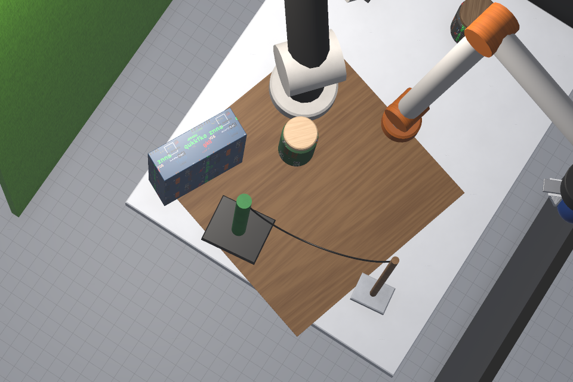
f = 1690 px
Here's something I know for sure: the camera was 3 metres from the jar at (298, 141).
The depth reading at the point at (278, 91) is 3.11 metres.
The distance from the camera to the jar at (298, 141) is 3 metres.
